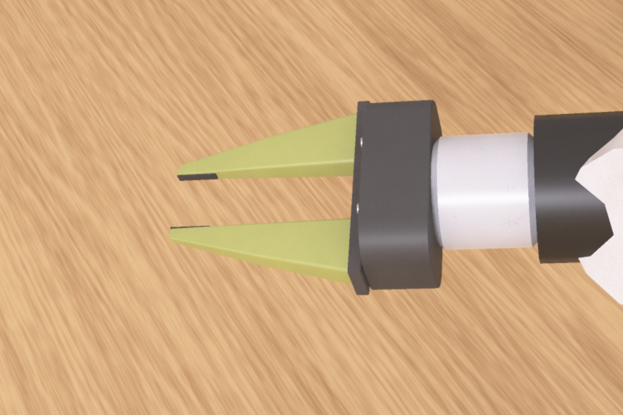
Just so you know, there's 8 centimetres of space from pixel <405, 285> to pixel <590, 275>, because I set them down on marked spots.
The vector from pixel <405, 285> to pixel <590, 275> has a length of 8 centimetres.
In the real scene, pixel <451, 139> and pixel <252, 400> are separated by 22 centimetres, point to point.
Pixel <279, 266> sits 57 centimetres from the camera.
